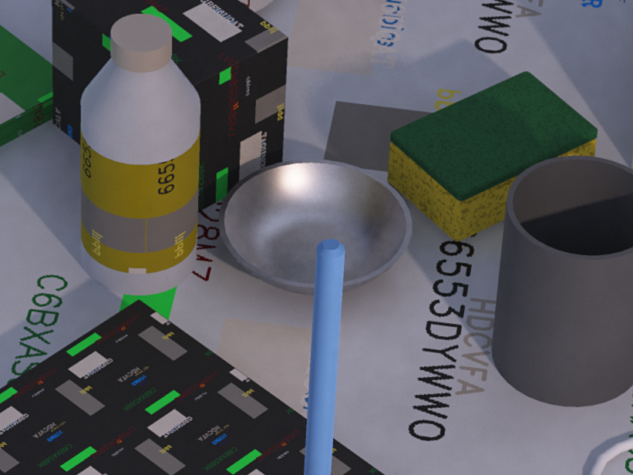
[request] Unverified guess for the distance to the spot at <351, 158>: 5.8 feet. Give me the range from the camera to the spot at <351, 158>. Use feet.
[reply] 6.3 feet
